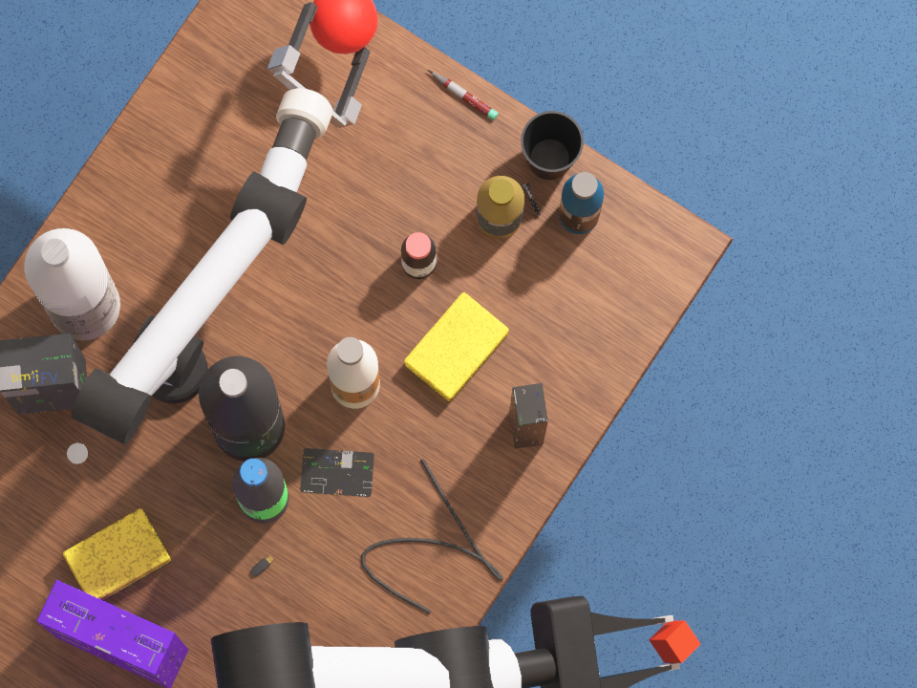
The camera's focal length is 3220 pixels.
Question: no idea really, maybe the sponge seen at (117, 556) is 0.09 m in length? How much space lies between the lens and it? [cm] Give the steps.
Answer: Real span: about 10.6 cm
Edge pixels: (77, 579), (155, 535)
Span in the image = sqrt((155 - 77)^2 + (579 - 535)^2) = 90 px
Distance from the camera = focal length * real span / span in the image = 3220 * 10.6 / 90 = 379.2 cm
